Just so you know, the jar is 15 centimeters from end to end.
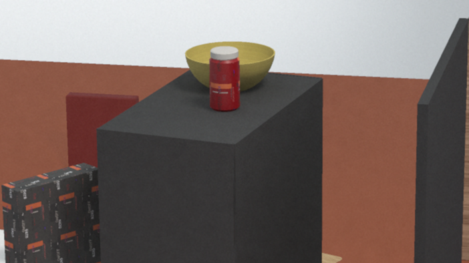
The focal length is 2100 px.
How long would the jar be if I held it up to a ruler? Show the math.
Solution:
Actual size ≈ 15.0 cm (given)
No estimate is needed, so the answer is 15.0 cm.
